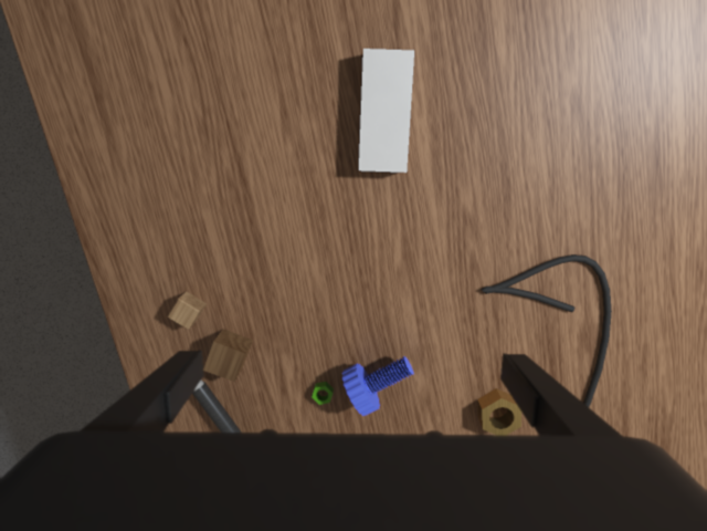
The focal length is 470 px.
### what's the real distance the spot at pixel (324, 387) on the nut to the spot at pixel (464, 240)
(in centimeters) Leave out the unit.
20.3

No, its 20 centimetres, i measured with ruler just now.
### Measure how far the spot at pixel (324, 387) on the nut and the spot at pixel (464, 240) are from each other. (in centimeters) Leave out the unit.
20

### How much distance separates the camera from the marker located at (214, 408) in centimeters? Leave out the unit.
47.8

